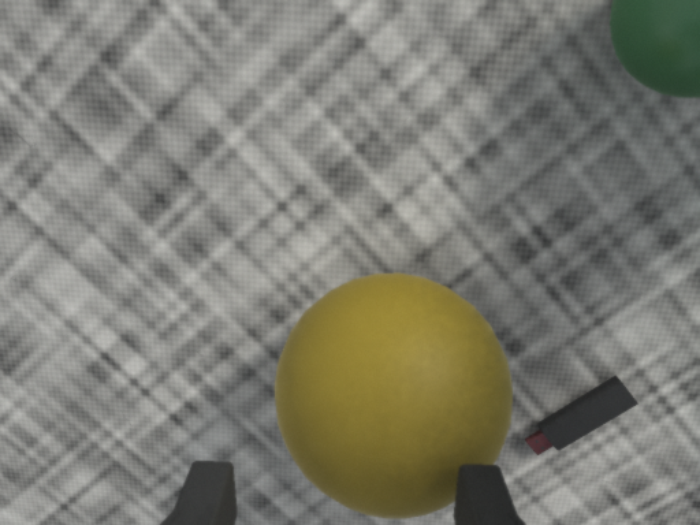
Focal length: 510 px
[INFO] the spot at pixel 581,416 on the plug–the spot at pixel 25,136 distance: 208 millimeters
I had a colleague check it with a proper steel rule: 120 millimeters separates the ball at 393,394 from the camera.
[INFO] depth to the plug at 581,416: 188 millimeters
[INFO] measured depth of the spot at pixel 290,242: 178 millimeters
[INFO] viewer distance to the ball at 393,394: 120 millimeters
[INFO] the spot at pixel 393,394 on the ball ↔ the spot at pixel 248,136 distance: 97 millimeters
